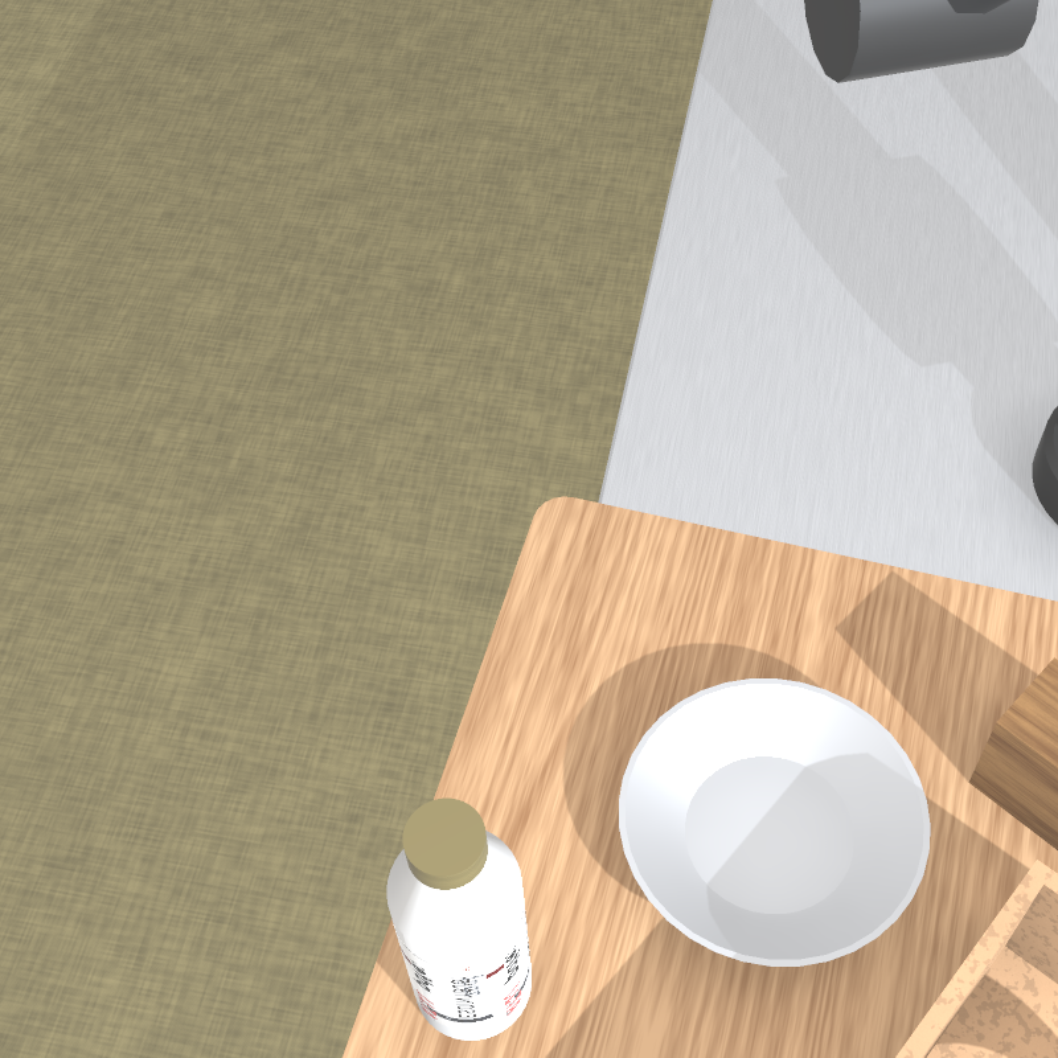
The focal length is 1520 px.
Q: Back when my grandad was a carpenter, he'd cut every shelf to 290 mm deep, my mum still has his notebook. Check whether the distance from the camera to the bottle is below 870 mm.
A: yep
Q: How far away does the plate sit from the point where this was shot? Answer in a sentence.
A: It's roughly 715 mm from the lens.
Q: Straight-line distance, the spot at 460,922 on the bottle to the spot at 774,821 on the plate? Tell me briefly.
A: Looks like 203 mm.
